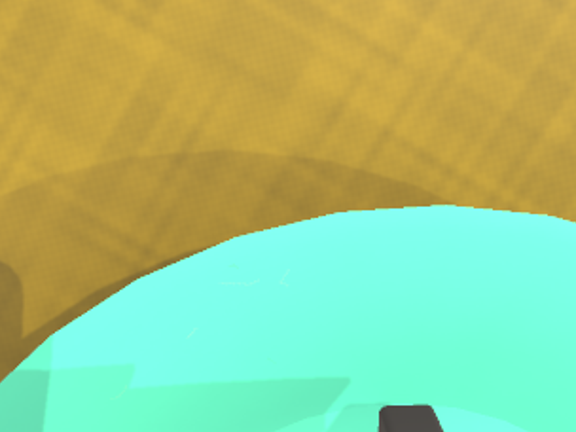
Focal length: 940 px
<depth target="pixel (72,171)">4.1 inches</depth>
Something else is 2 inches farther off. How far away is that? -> 6.1 inches
